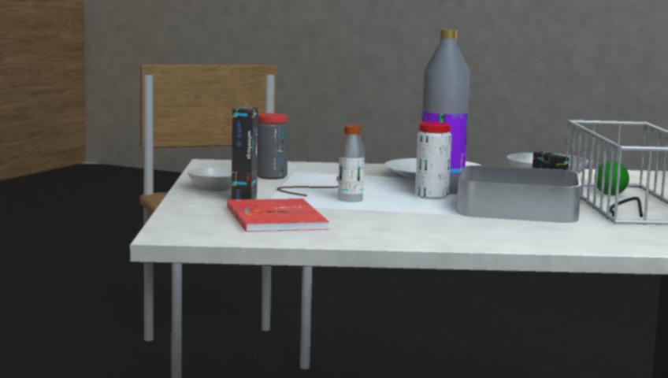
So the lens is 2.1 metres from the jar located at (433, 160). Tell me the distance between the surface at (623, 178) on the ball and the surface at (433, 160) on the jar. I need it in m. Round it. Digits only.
0.4
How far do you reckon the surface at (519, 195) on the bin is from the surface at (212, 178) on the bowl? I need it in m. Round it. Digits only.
0.6
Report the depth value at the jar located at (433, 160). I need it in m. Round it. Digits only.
2.1
